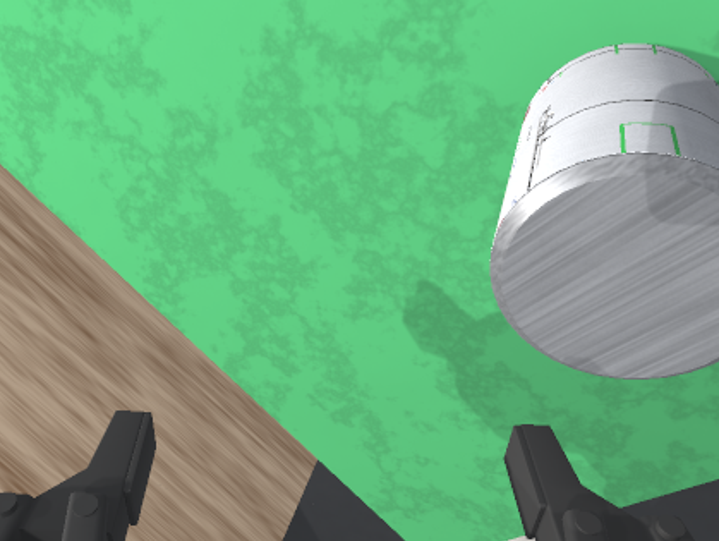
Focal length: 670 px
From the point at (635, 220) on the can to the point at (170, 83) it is 23.1 centimetres.
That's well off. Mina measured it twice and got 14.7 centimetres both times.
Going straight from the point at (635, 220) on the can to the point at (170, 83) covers 14.7 centimetres.
